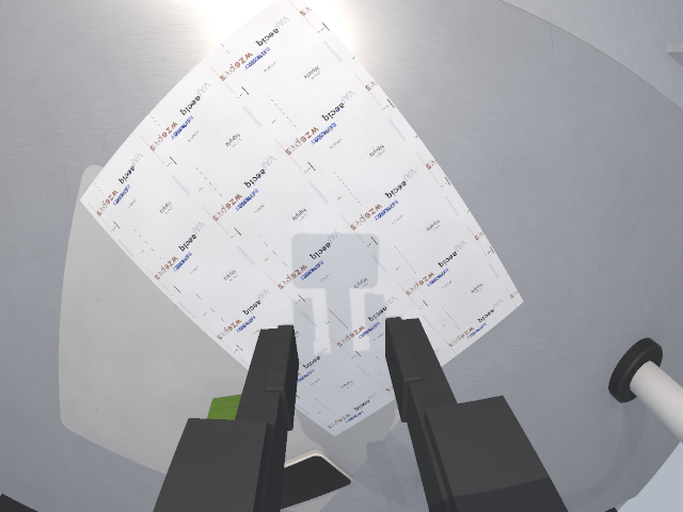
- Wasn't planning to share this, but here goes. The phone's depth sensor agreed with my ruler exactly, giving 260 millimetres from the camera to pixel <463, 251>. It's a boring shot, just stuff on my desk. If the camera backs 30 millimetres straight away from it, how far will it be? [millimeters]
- 290 millimetres.
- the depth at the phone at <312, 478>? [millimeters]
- 323 millimetres.
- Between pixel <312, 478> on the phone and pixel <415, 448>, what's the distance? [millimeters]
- 299 millimetres.
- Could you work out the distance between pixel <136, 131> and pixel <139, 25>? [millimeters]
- 79 millimetres.
